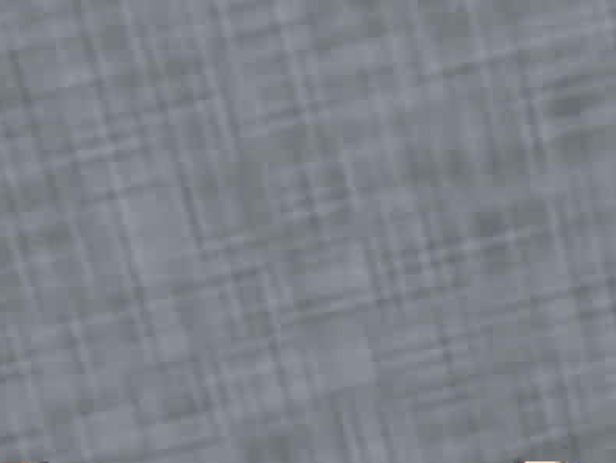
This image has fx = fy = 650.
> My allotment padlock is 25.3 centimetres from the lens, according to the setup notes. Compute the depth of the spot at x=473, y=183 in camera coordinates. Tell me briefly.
The camera is separated from the spot at x=473, y=183 by 19.6 centimetres.
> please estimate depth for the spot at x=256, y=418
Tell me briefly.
In camera coordinates, the spot at x=256, y=418 has a depth of 20.5 centimetres.
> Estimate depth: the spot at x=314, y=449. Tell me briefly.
The spot at x=314, y=449 sits 20.6 centimetres from the camera.
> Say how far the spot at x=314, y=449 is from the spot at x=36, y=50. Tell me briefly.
The distance from the spot at x=314, y=449 to the spot at x=36, y=50 is 14.8 centimetres.
